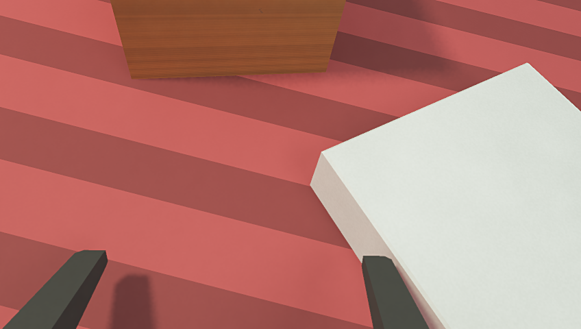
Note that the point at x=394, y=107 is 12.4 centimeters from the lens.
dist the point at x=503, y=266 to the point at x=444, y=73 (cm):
7.1
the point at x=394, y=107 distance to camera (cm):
12.4
